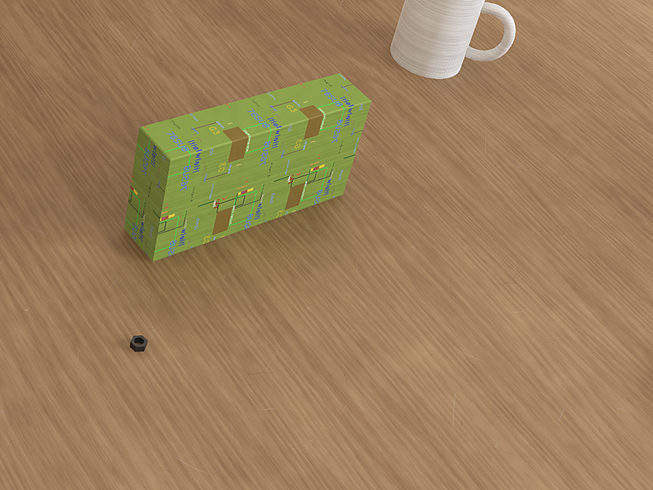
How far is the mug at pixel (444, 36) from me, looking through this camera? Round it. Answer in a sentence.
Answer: The depth is 1.03 m.
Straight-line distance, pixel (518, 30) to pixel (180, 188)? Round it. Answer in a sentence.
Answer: My estimate is 0.52 m.
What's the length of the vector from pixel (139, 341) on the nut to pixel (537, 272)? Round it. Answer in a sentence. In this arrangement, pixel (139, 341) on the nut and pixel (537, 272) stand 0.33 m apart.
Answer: You said it's 0.33 m.
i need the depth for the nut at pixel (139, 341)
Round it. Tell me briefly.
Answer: 0.77 m.
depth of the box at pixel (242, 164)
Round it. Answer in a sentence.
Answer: The depth is 0.82 m.
